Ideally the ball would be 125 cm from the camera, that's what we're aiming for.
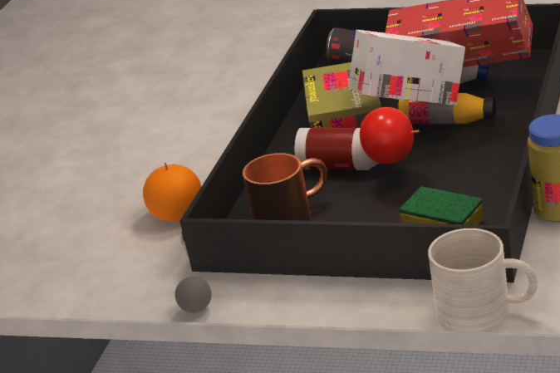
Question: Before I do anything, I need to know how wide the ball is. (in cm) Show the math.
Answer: Distance: about 154.8 cm
Edge pixels: (180, 307), (206, 281)
Span in pixels = sqrt((206 - 180)^2 + (307 - 281)^2) = 37 px
Focal length: about 1330 px
Real span = distance * span in pixels / focal length = 154.8 * 37 / 1330 = 4.3 cm
